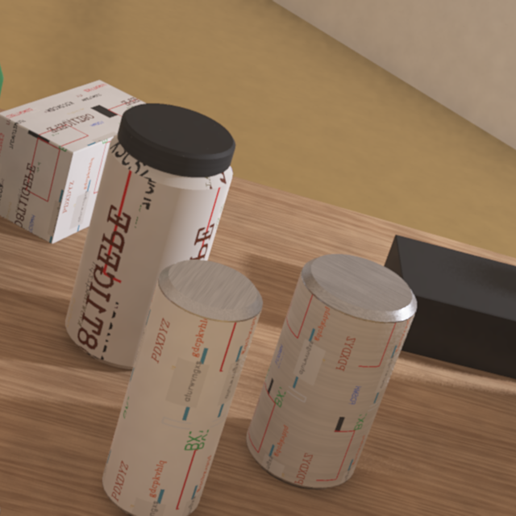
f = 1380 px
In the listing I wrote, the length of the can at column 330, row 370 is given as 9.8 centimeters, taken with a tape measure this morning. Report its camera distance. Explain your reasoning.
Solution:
Actual size ≈ 9.8 cm, as given
Edges: (293, 486), (369, 259)
Size in the image = √((369 - 293)² + (486 - 259)²) = 239 px
Depth = focal length · actual size / size in the image = 1380 · 9.8 / 239 = 56.6 cm
